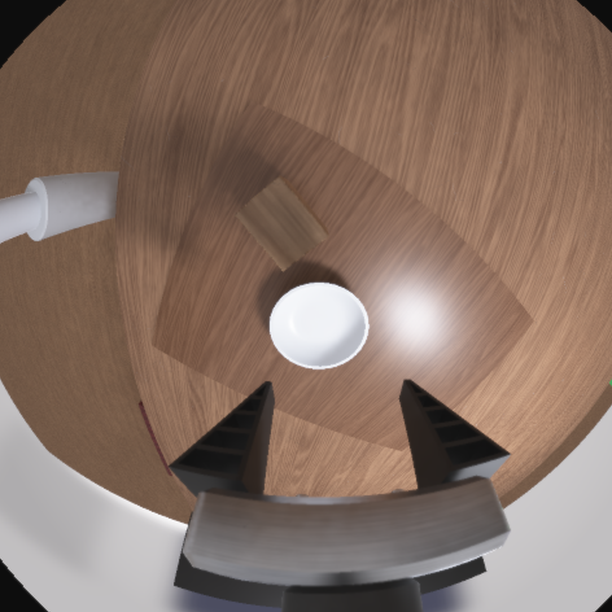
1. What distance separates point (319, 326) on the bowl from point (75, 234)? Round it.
About 1.32 meters apart.
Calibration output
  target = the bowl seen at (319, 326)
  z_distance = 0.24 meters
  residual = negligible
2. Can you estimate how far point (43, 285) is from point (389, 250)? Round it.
It comes to 1.79 meters.
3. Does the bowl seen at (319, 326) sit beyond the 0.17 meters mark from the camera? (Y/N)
Y
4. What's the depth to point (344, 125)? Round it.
The camera is 0.17 meters from point (344, 125).
